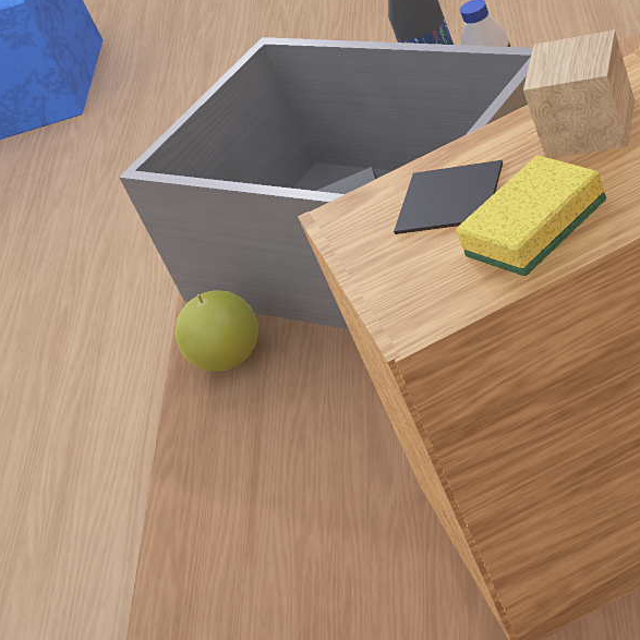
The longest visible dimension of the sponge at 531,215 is 9.6 cm.
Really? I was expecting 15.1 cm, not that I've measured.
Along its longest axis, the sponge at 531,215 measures 9.6 cm.
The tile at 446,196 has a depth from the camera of 115.2 cm.
